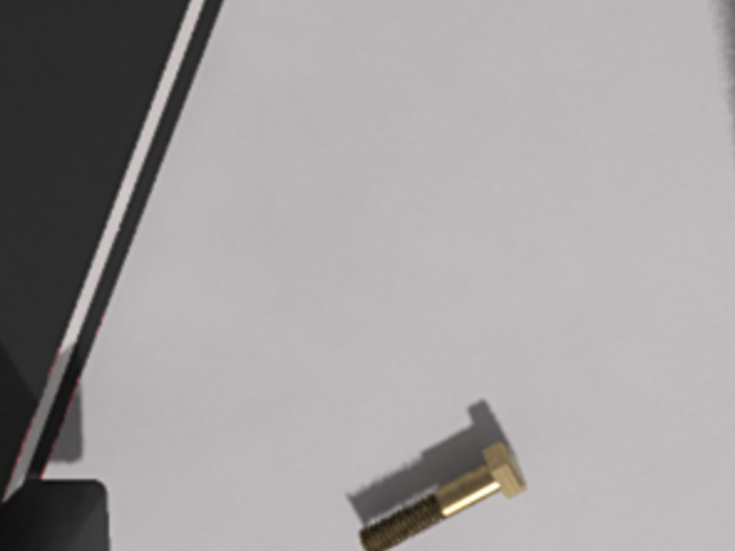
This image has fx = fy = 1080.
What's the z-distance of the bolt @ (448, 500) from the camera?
134 millimetres
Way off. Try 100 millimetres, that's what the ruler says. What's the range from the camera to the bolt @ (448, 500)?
100 millimetres
